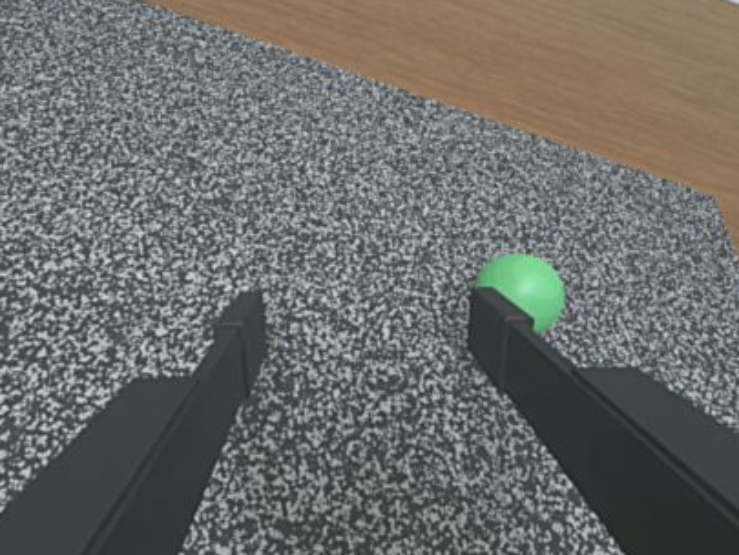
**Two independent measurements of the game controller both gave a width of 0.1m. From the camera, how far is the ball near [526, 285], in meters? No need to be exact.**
Somewhere near 0.17m.

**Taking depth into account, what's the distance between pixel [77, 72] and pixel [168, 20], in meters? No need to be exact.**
I get 0.09m.

